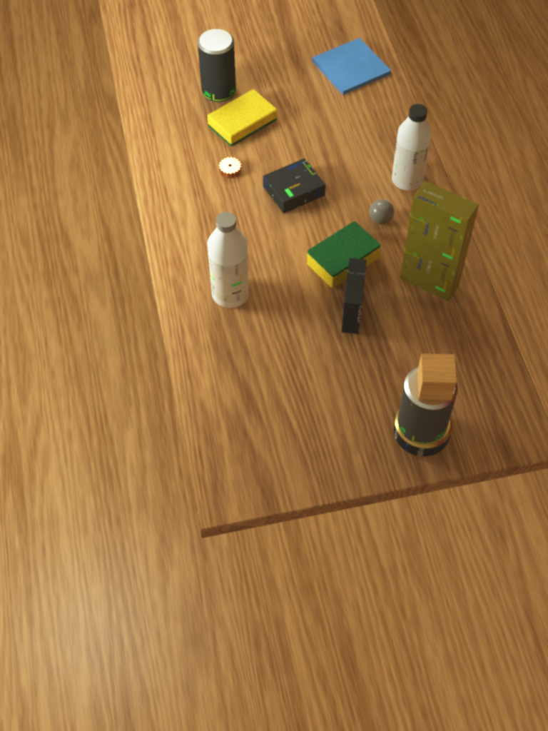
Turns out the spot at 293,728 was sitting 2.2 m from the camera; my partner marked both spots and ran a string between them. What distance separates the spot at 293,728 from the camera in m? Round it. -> 2.2 m
